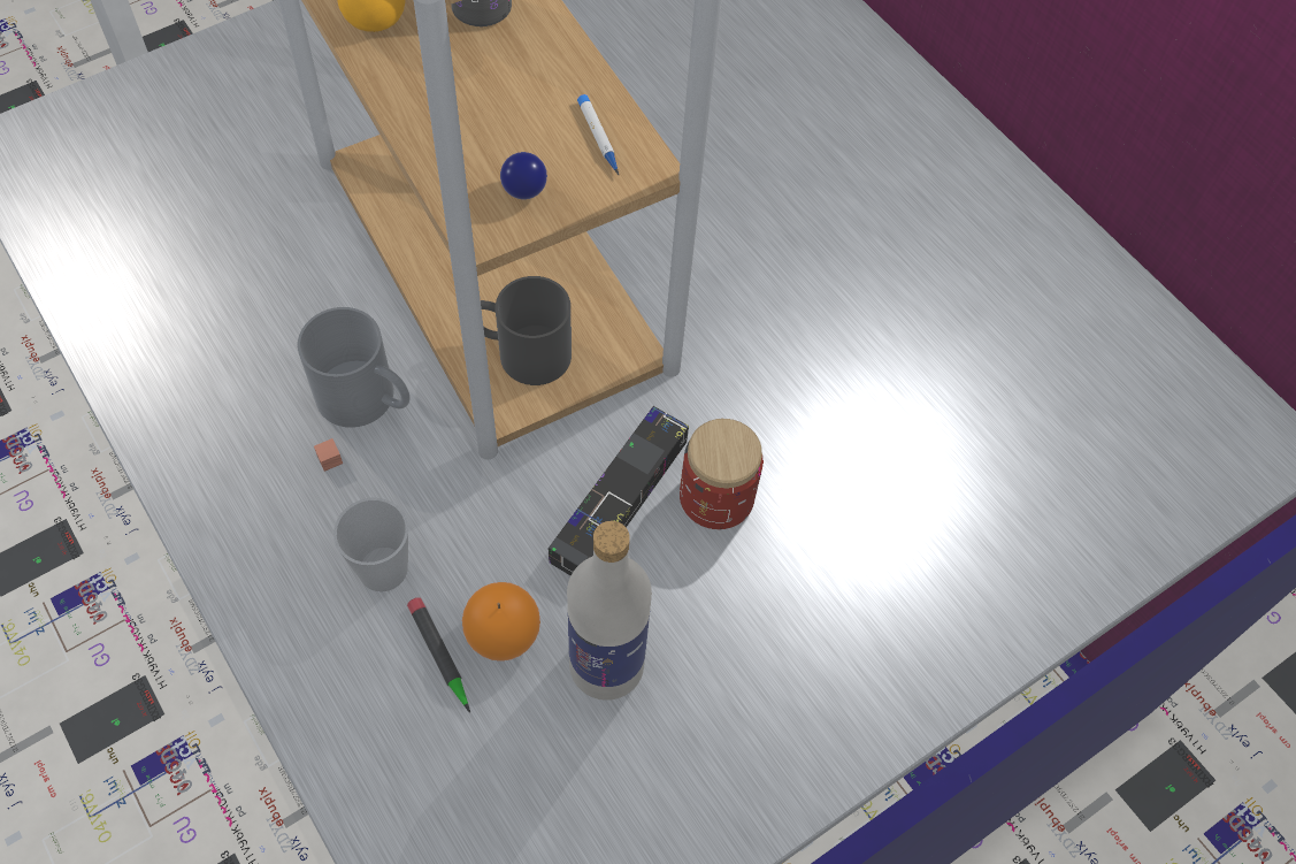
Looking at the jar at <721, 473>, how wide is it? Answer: I'd say 0.08 metres.
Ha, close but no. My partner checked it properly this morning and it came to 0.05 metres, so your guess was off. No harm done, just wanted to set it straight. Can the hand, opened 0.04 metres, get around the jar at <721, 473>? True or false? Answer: False.
